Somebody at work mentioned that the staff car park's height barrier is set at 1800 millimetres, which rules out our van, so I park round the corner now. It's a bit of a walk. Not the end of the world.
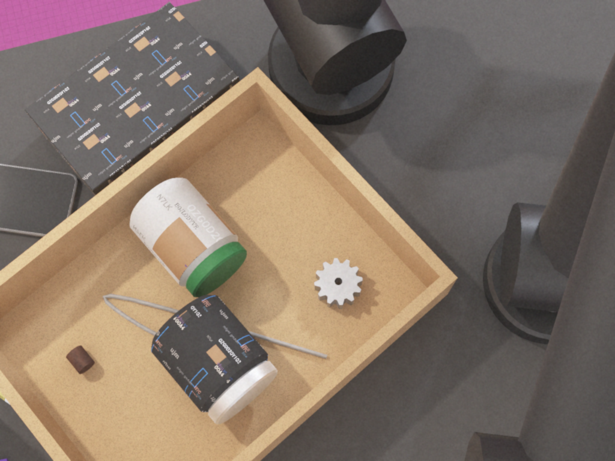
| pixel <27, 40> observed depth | 1890 millimetres |
